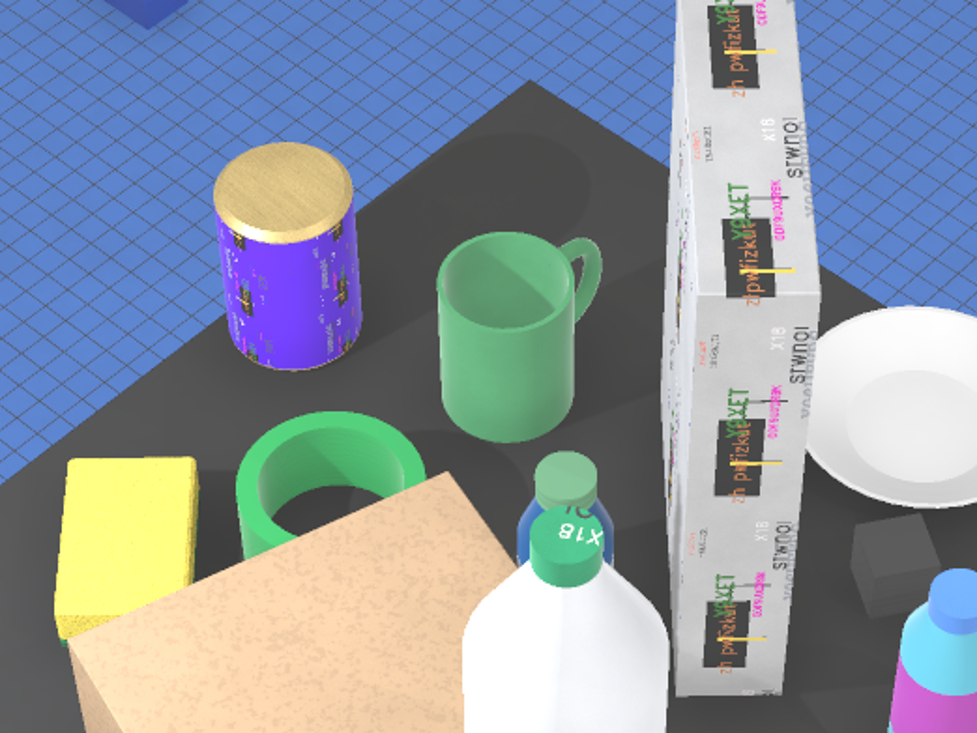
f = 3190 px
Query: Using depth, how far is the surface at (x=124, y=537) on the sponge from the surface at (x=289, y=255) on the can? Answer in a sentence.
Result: A straight line from the surface at (x=124, y=537) on the sponge to the surface at (x=289, y=255) on the can would be 0.17 m long.
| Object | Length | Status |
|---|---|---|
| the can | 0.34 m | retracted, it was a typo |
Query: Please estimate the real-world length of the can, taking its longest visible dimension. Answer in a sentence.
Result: The span of the can along its longest direction is 0.12 m.
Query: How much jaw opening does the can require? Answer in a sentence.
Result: The width across the can works out to 0.07 m.
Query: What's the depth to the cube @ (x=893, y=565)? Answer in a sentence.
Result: The range from the camera to the cube @ (x=893, y=565) is 1.63 m.
